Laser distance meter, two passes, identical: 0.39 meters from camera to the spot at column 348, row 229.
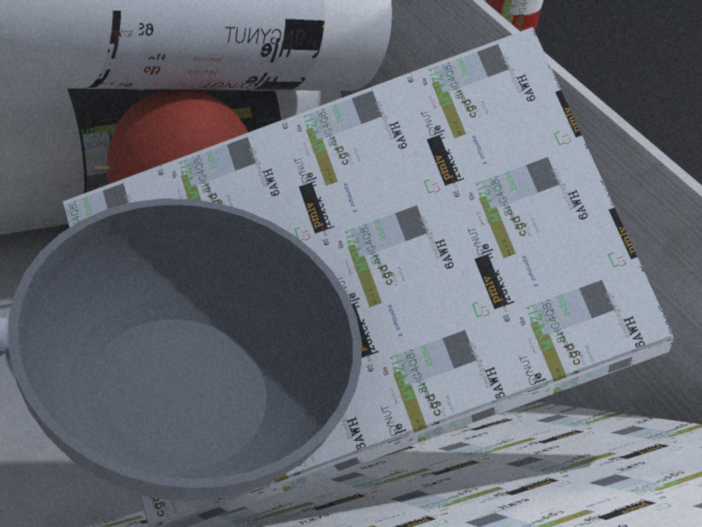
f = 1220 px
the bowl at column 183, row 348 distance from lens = 0.38 meters.
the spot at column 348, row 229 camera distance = 0.39 meters.
